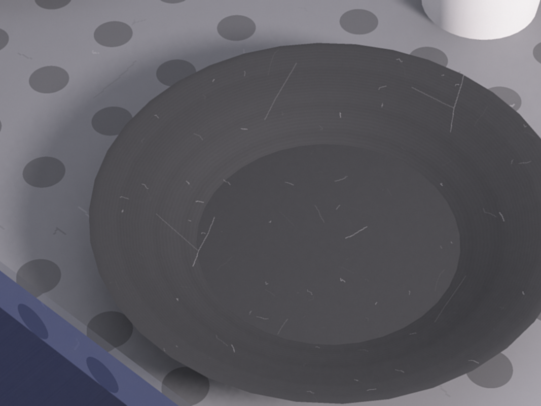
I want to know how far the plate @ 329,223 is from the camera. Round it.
about 53 cm

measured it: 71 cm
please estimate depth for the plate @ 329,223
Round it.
71 cm

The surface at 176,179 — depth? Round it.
about 72 cm

